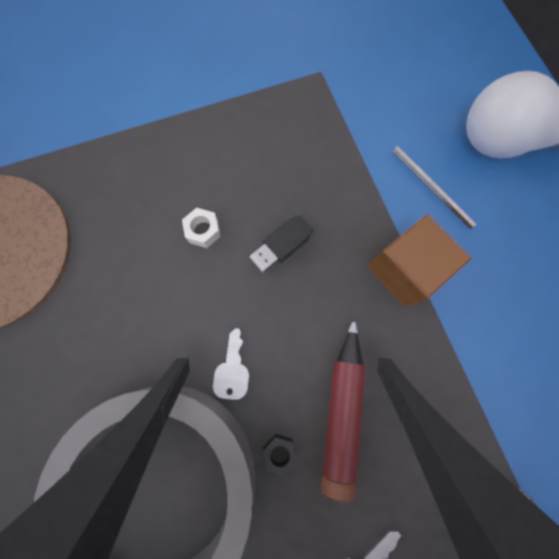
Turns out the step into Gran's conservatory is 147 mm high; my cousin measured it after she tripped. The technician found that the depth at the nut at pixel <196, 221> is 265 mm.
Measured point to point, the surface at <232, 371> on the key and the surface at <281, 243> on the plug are 107 mm apart.
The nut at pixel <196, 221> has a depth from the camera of 265 mm.
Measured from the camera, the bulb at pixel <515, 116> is 239 mm away.
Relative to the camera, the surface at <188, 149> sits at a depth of 288 mm.
